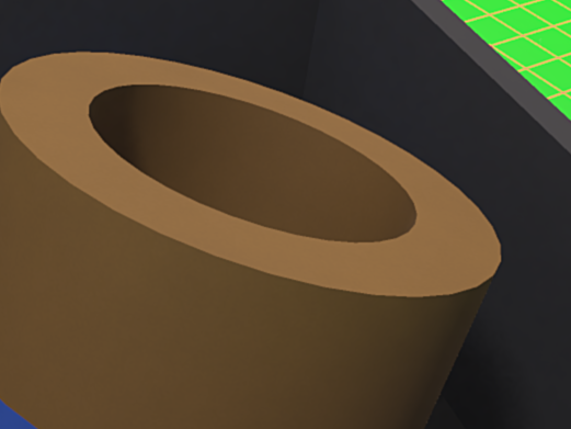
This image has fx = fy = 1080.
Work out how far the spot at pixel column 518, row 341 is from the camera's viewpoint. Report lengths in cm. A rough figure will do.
approx. 33 cm
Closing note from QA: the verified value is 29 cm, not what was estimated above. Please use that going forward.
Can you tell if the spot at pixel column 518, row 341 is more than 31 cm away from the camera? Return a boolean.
false
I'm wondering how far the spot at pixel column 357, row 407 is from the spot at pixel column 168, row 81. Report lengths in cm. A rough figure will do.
approx. 9 cm
